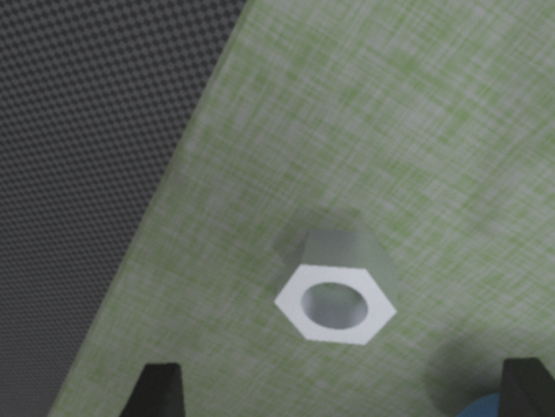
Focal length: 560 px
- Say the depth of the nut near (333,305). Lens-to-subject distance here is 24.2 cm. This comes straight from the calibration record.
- 24.2 cm
